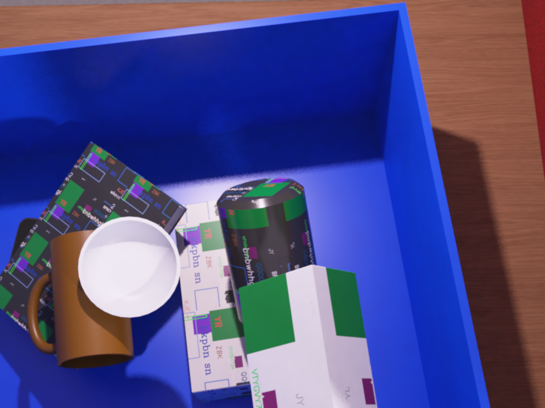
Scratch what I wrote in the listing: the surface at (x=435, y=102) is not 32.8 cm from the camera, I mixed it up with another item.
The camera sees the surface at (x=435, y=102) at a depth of 109.1 cm.
